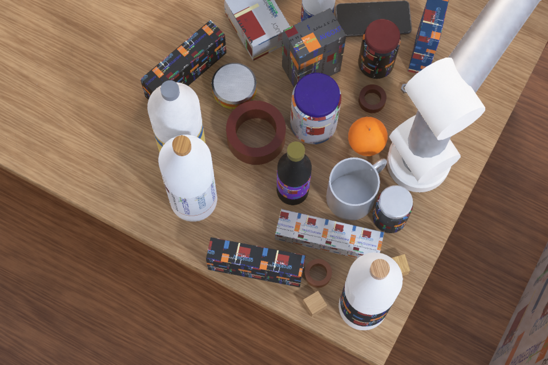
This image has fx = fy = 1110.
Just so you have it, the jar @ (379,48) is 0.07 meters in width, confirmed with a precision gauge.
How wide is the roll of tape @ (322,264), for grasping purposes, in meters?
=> 0.05 meters
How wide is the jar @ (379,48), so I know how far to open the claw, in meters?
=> 0.07 meters
